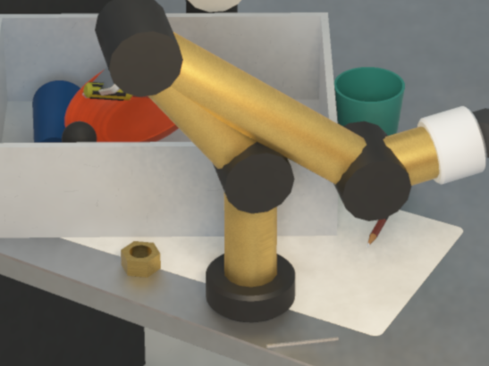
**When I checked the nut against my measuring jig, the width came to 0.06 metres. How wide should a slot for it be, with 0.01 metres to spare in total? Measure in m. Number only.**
0.07

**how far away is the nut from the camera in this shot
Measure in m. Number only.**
3.44

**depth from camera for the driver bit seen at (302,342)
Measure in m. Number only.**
3.3

